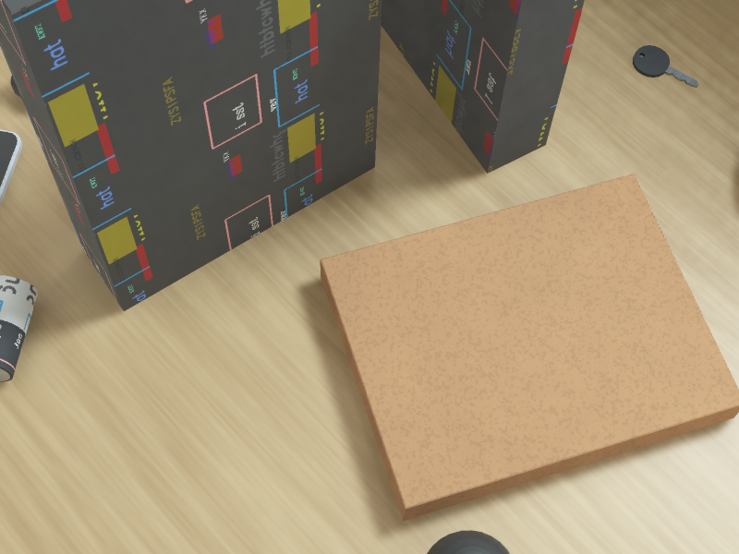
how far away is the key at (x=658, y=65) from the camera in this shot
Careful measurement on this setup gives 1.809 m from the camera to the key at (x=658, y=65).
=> 1.809 m
